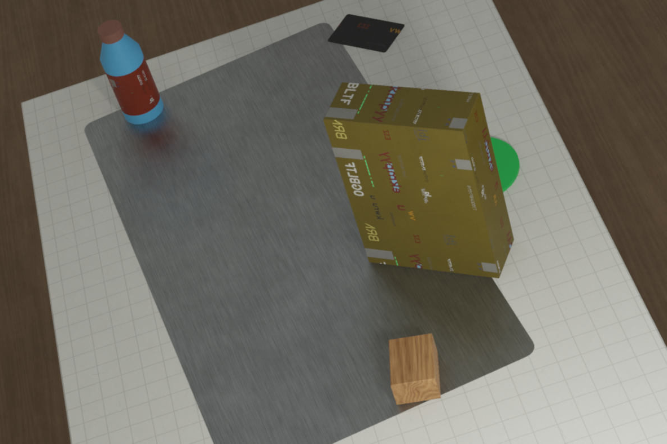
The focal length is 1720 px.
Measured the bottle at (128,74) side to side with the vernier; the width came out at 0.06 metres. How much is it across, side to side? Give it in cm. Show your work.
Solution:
Real size: about 6.0 cm (given)
Answer: 6.0 cm
